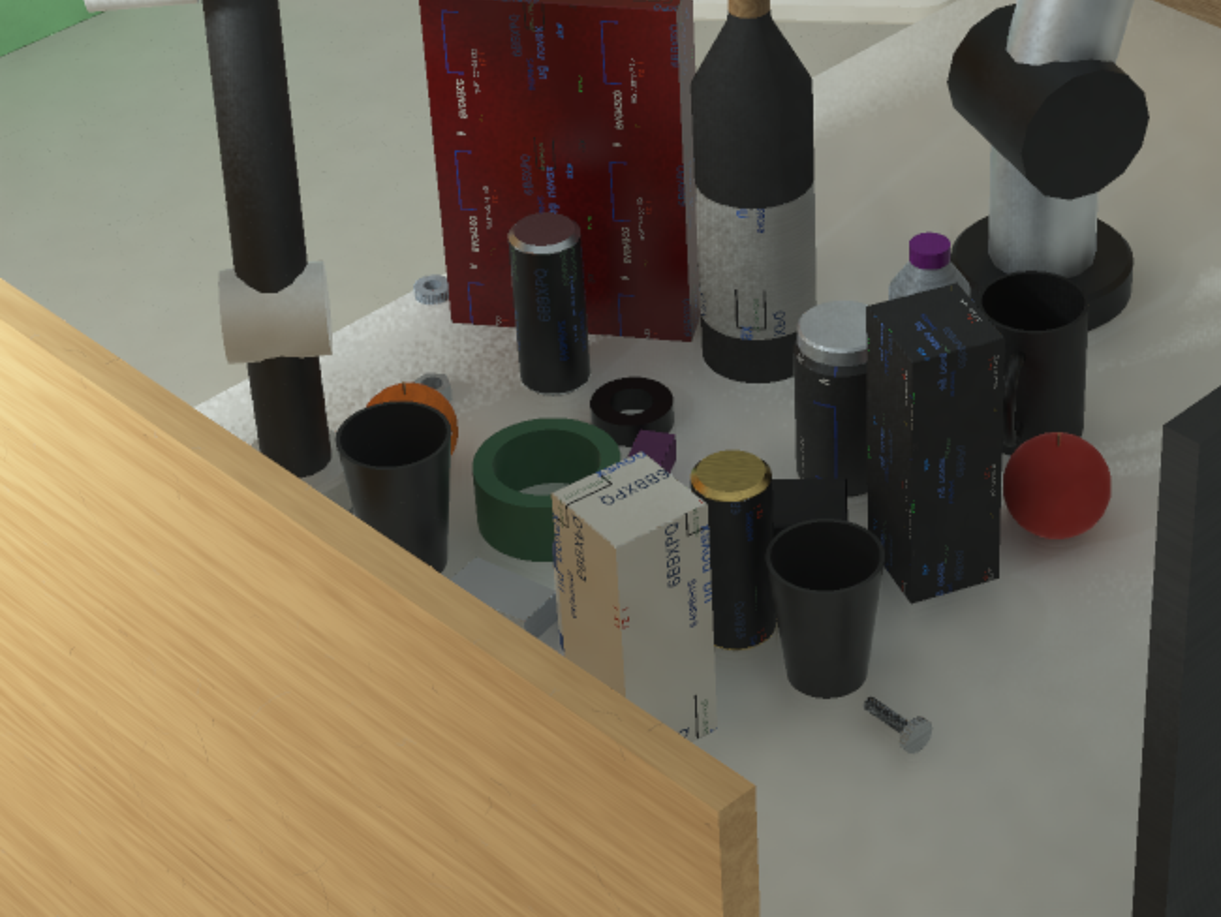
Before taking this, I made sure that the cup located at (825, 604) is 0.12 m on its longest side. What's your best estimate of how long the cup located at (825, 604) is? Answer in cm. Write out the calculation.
Actual size ≈ 12.0 cm, as given
There's nothing to calculate: the length is 12.0 cm.
